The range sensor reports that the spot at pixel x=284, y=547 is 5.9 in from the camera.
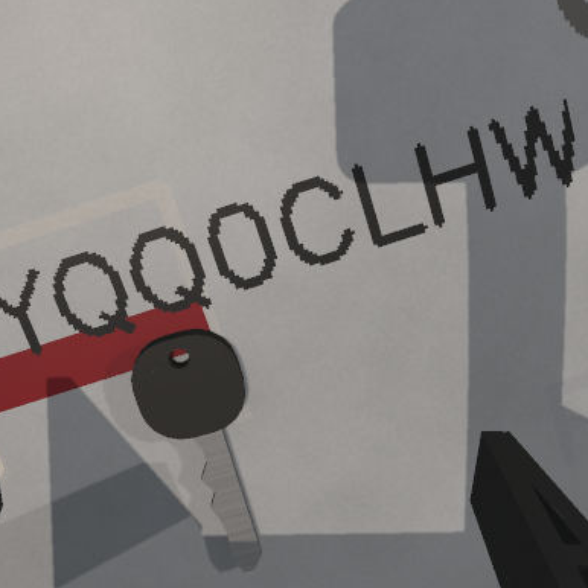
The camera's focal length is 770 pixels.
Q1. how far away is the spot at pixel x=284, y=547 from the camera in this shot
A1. 5.9 in

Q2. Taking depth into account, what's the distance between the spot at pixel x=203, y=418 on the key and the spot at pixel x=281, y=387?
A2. approximately 0.6 in

